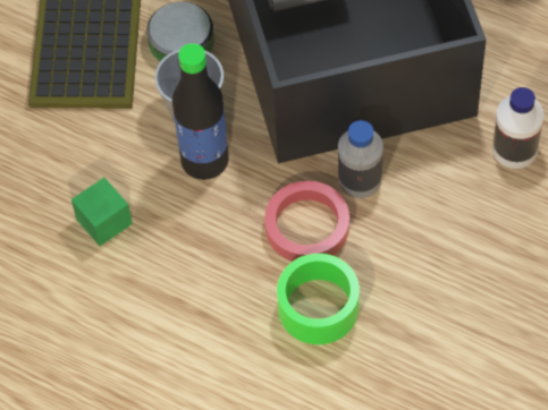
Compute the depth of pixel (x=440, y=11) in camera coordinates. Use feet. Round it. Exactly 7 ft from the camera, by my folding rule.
7 ft
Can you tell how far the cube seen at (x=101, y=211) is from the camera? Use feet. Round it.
7 ft
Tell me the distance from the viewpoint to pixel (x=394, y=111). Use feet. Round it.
7 ft
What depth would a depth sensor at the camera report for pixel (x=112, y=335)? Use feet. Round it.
7 ft
